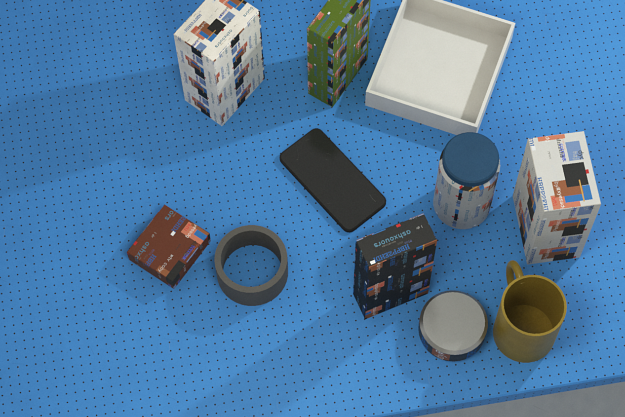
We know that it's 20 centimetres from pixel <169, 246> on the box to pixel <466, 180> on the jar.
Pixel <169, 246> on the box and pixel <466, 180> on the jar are 20 centimetres apart.
